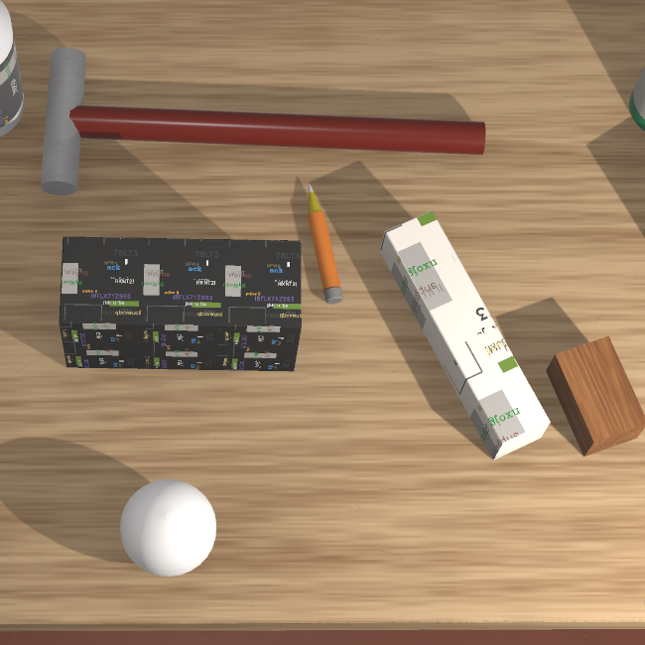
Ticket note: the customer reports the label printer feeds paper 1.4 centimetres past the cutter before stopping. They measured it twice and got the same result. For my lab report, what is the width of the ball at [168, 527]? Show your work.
Distance from the camera: about 130.1 cm
Endpoints: (120, 527), (215, 527)
Size in the image = 215 - 120 = 95 px
Focal length: about 1940 px
Physical size = distance from the camera * size in the image / focal length = 130.1 * 95 / 1940 = 6.4 cm
